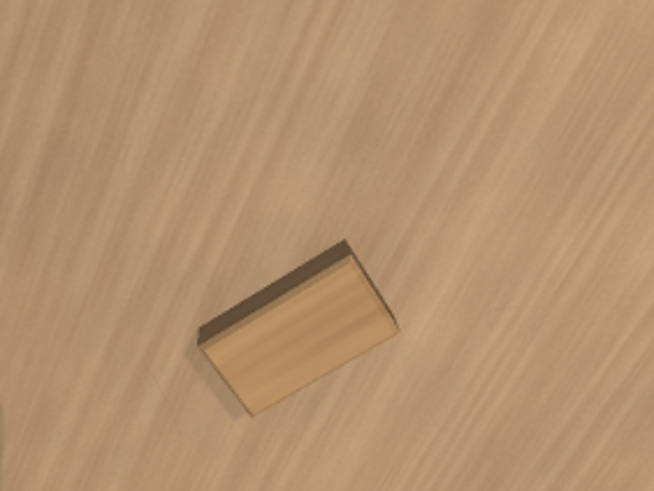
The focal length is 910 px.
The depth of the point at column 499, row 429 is 21.7 centimetres.
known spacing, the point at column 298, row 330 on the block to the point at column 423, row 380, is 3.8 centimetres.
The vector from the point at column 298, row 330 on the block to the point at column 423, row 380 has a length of 3.8 centimetres.
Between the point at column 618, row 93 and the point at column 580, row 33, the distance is 1.5 centimetres.
